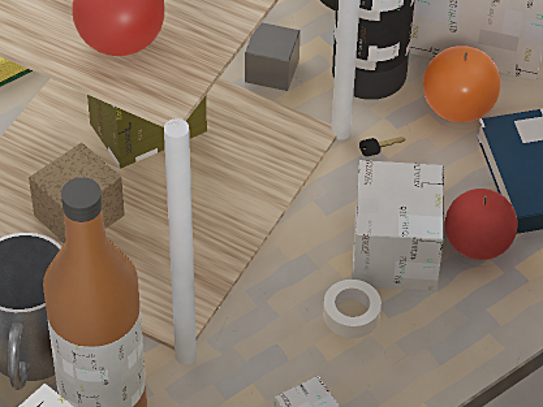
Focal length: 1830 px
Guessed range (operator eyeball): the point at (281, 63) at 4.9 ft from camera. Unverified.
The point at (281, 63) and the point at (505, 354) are 1.2 ft apart.
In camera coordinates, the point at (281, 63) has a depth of 5.9 ft.
